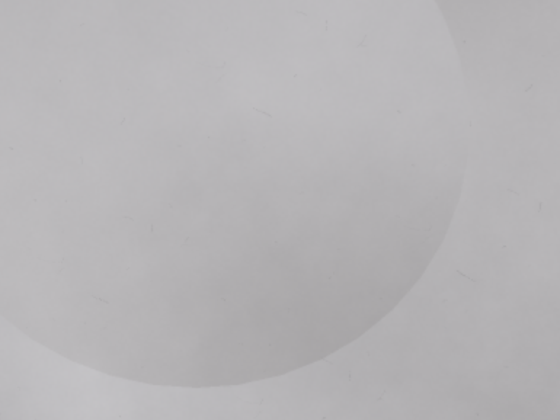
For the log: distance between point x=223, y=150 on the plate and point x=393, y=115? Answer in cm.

3.3 centimeters

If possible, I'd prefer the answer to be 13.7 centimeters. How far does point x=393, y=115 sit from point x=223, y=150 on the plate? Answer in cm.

3.3 centimeters

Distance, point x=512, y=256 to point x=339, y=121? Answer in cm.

4.3 centimeters

